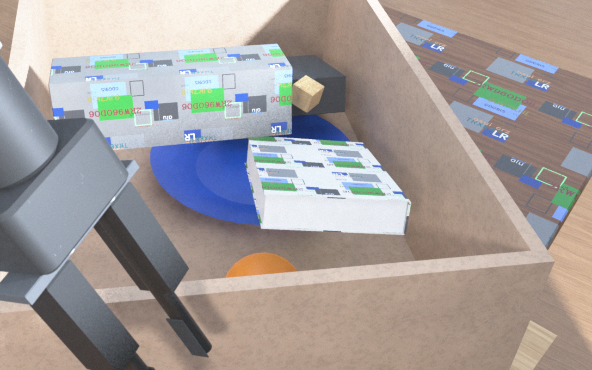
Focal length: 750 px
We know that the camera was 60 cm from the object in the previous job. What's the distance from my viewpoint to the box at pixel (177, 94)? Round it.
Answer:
Around 69 cm.
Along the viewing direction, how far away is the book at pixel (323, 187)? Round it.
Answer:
The depth is 61 cm.
